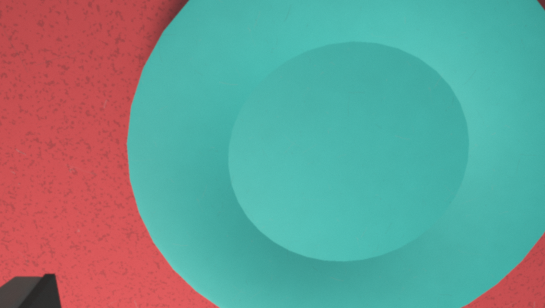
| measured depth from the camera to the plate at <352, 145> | 19.9 cm. |
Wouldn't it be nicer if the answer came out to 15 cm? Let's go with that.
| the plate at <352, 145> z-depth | 19.9 cm. |
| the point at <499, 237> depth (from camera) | 20.7 cm. |
